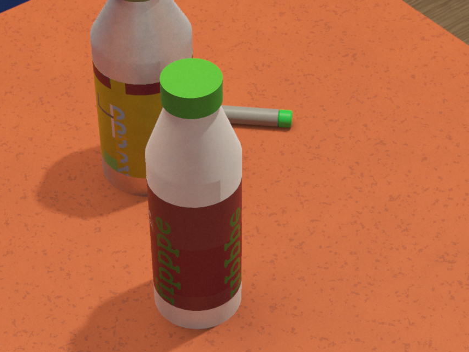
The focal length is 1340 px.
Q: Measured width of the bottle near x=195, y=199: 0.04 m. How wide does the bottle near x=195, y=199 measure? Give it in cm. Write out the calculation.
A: True size = 4.0 cm, as given
Answer: 4.0 cm
